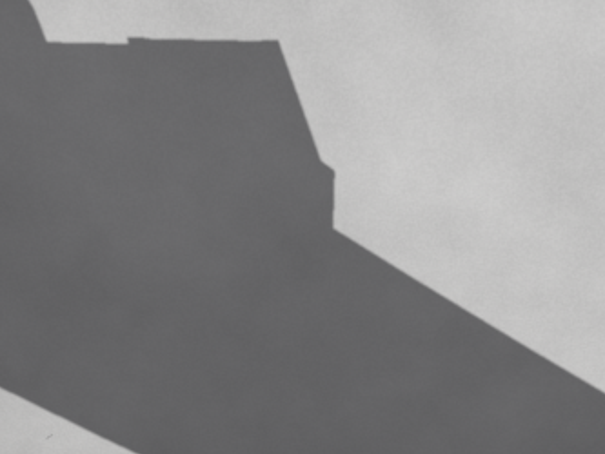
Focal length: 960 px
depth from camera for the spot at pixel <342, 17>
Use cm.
21.6 centimetres.
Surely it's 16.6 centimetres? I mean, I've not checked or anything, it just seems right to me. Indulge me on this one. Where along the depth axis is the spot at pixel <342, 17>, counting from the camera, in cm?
21.6 centimetres.
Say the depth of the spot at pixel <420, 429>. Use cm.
26.4 centimetres.
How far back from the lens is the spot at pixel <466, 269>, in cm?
24.2 centimetres.
